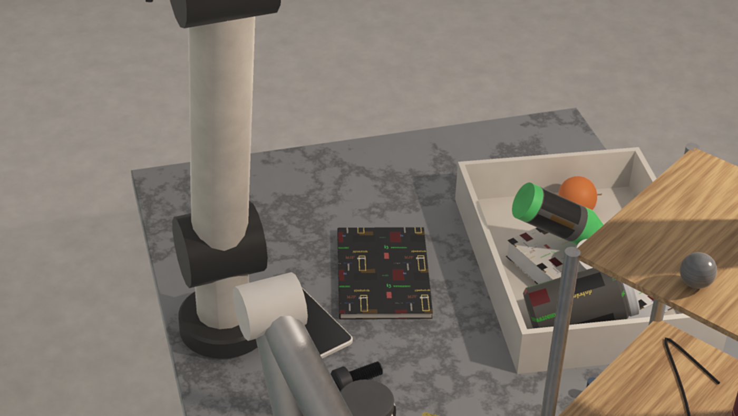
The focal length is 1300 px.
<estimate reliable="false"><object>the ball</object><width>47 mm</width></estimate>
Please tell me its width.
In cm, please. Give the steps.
Depth ≈ 118.4 cm
Endpoints: (679, 270), (716, 270)
Span in pixels = 716 - 679 = 37 px
True span = depth · span in pixels / focal length = 118.4 · 37 / 1300 = 3.4 cm
